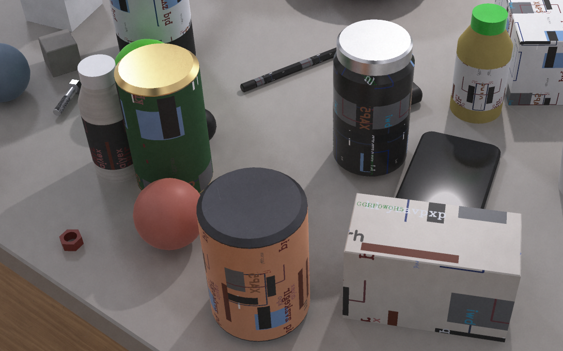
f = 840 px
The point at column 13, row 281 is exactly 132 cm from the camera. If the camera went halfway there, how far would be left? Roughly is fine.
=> 66 cm
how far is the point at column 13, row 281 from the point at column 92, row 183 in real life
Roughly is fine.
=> 74 cm
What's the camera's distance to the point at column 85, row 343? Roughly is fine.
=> 123 cm
